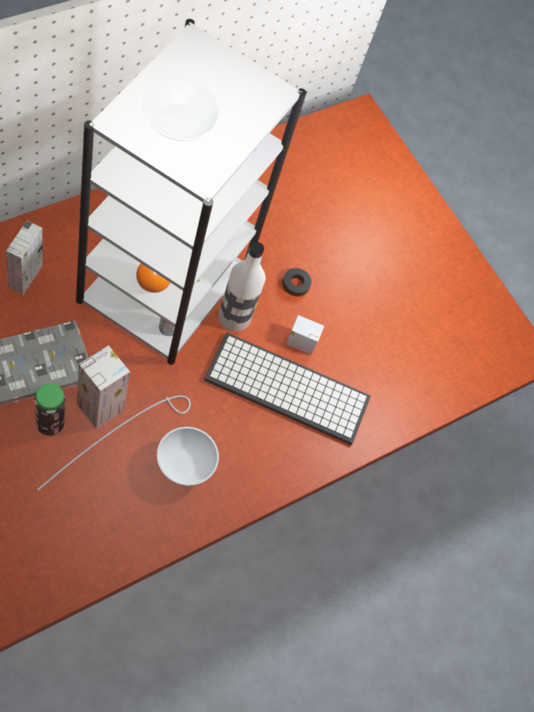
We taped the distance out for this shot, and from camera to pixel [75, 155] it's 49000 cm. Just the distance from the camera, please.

I think there's been a mix-up: it looks like 249 cm, not 49000 cm.

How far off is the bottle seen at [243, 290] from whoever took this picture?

226 cm or so.

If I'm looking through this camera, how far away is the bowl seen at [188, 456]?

I'd say 226 cm.

